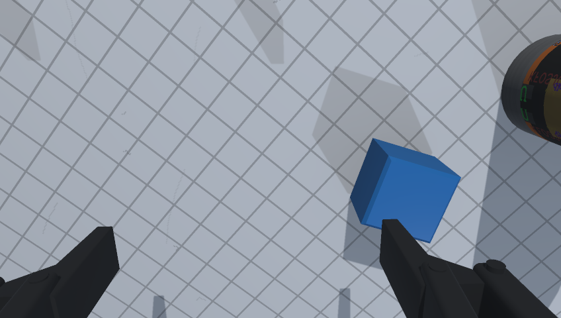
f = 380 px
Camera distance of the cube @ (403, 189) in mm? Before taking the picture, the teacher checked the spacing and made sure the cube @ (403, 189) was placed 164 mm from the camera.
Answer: 164 mm
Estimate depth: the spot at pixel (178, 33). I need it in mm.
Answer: about 178 mm
